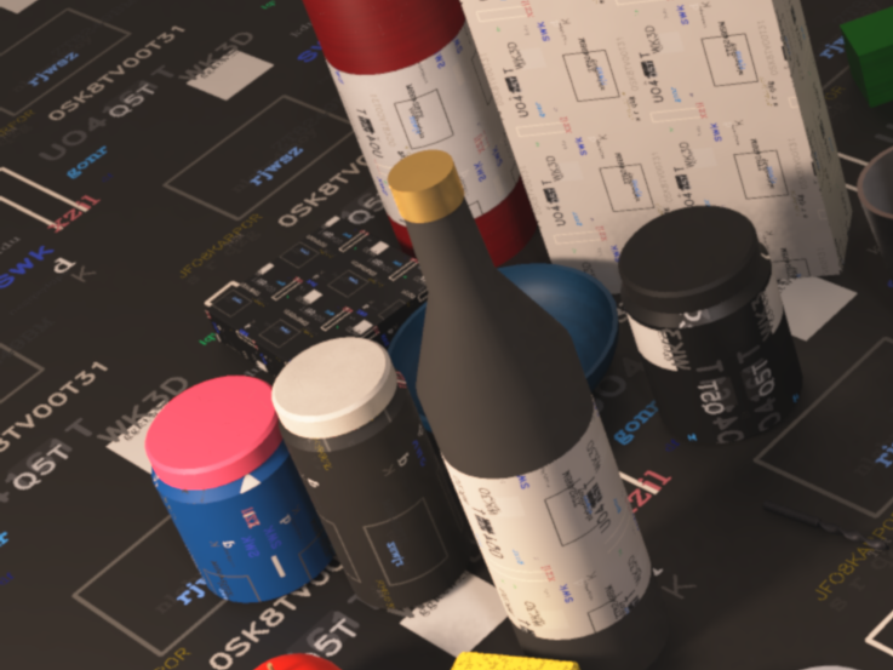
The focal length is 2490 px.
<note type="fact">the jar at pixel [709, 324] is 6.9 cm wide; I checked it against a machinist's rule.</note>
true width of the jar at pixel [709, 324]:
6.9 cm
